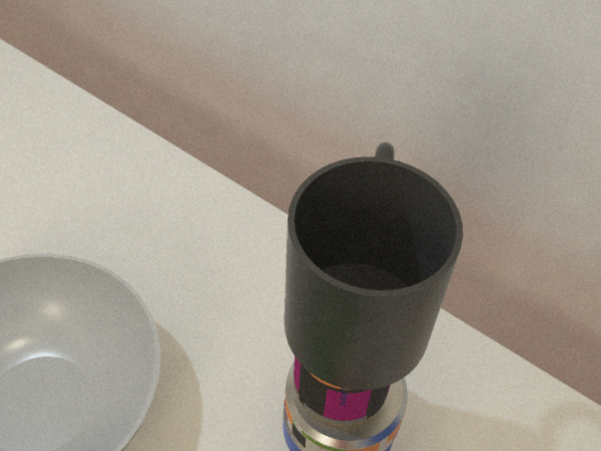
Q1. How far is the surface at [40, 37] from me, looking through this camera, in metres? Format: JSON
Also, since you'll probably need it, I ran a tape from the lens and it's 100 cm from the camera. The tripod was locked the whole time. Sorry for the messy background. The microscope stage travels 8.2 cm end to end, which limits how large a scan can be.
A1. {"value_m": 1}

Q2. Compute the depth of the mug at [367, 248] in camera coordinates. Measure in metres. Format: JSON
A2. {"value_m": 0.424}

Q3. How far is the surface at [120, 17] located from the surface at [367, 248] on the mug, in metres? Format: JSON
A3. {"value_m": 0.546}

